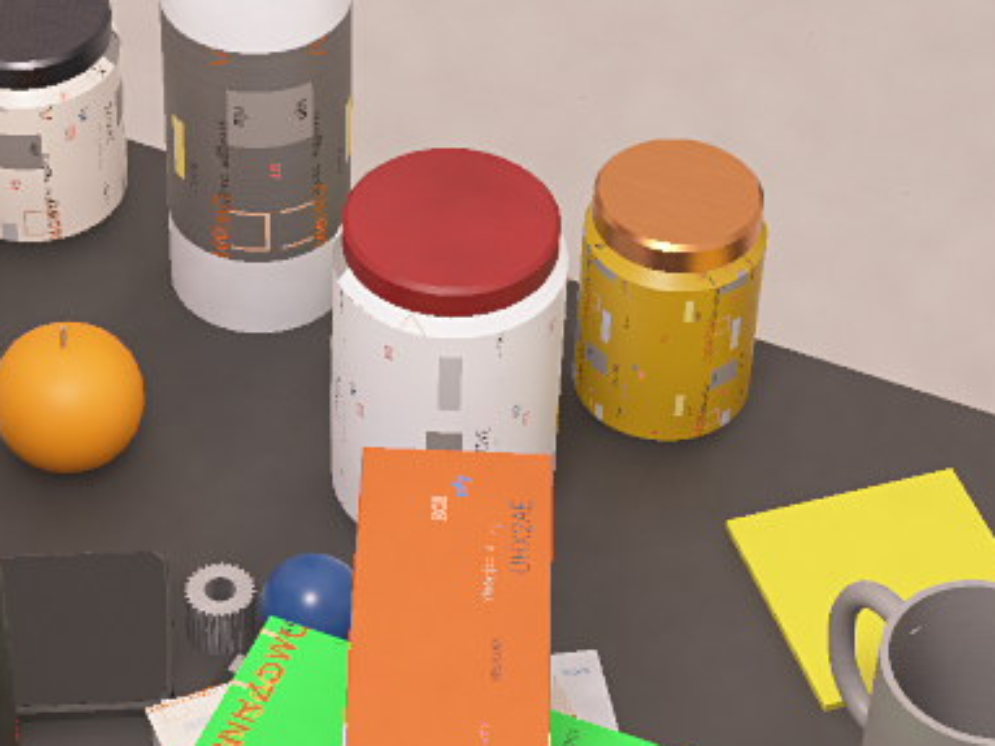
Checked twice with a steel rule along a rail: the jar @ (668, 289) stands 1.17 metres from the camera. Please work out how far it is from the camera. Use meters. 1.17 metres
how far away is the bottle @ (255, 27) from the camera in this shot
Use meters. roughly 1.17 metres
